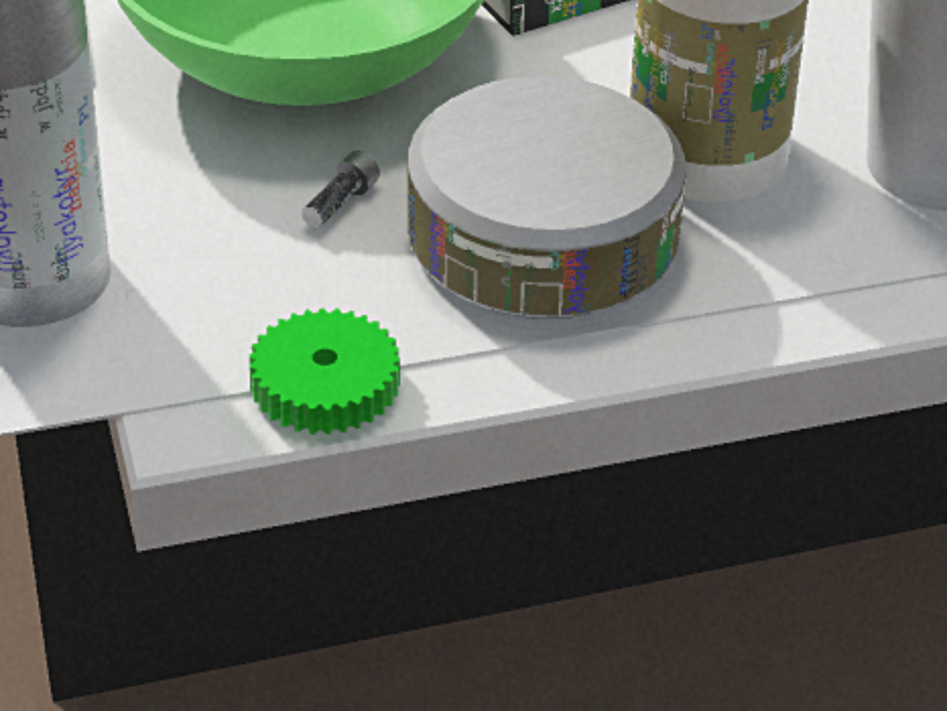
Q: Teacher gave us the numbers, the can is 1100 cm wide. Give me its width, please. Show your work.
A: 1100 cm can't be right, so I'll go by the picture.
Depth ≈ 73.1 cm
Endpoints: (409, 197), (681, 197)
Size in pixels = 681 - 409 = 272 px
Focal length ≈ 2430 px
True size = depth * size in pixels / focal length = 73.1 * 272 / 2430 = 8.2 cm
